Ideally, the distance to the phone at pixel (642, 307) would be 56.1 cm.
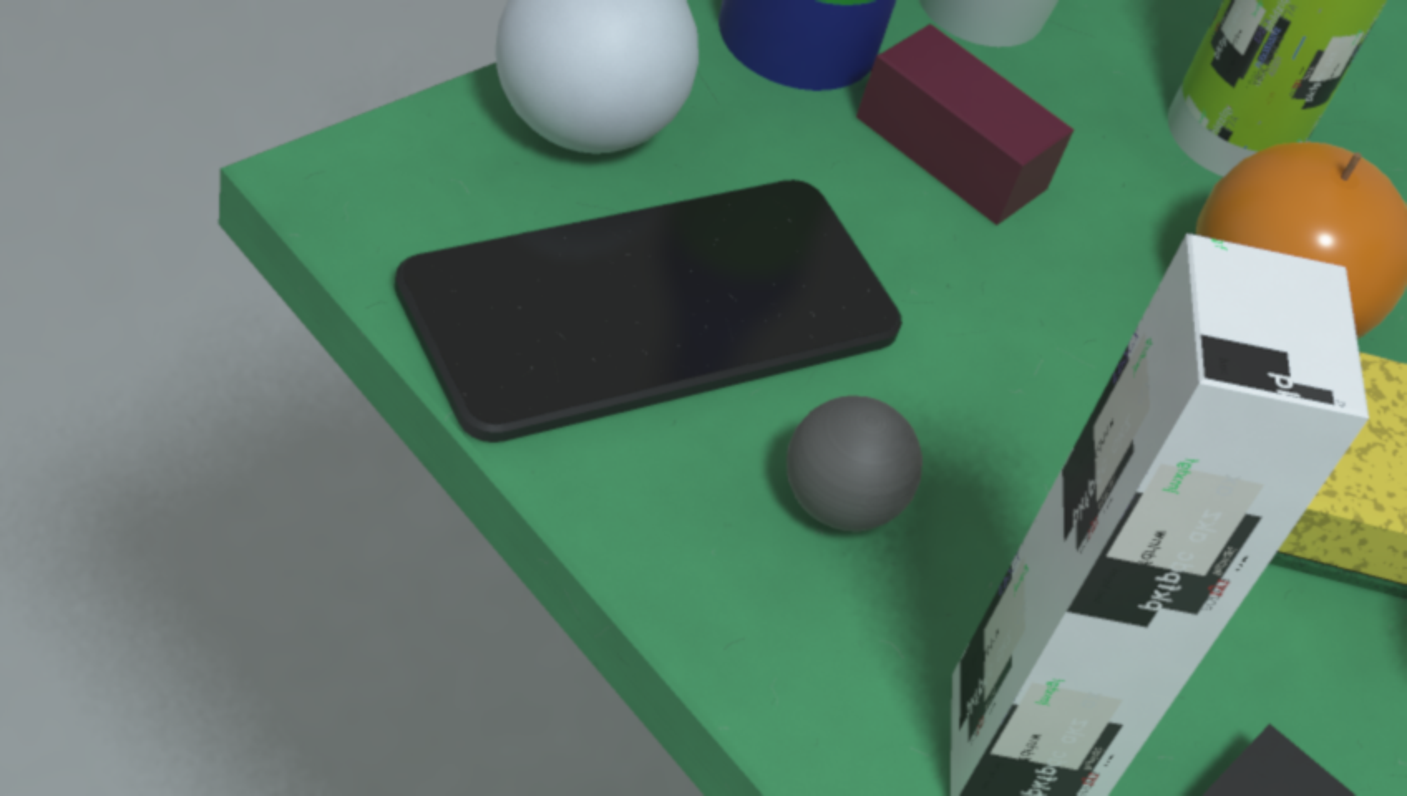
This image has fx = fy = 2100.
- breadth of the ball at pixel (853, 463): 3.9 cm
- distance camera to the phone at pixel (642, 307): 65.6 cm
